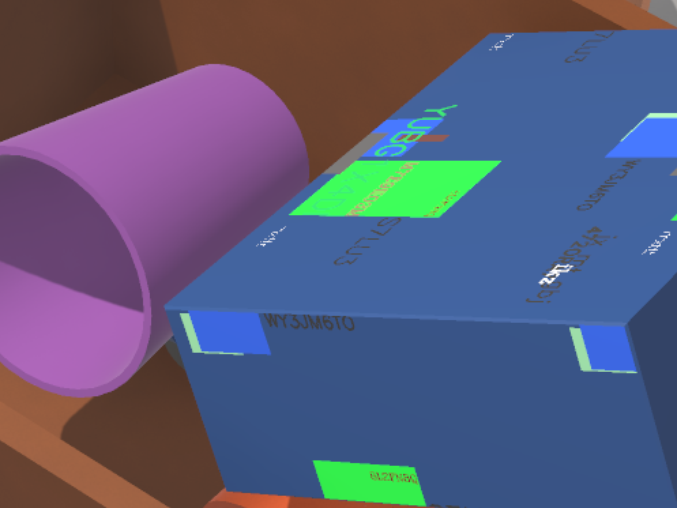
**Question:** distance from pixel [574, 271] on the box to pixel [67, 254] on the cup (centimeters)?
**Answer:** 26.6cm

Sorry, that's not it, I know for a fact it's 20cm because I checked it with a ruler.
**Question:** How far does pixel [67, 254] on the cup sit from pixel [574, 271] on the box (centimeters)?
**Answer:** 20cm

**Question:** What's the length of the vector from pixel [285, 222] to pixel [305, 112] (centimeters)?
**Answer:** 16.8cm

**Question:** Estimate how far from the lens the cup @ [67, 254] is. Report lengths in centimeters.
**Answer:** 84.7cm

